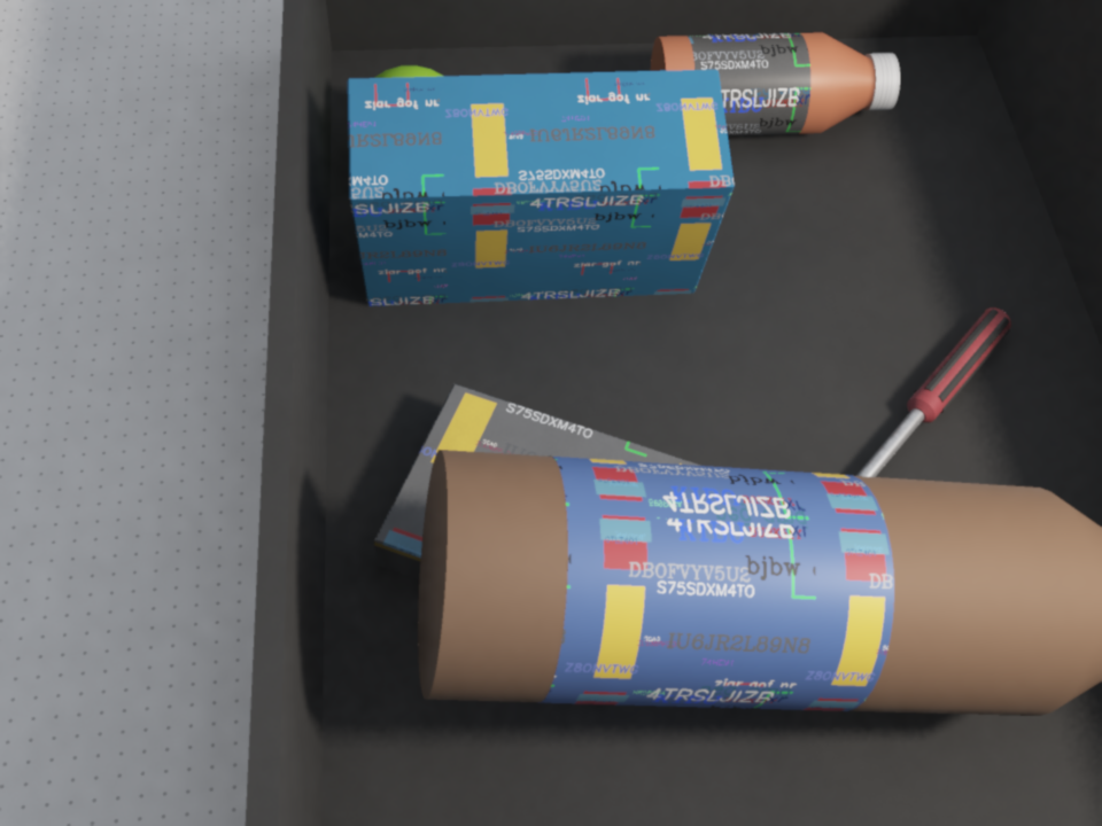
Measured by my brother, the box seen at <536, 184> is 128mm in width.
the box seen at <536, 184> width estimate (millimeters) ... 128
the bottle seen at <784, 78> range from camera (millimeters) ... 535
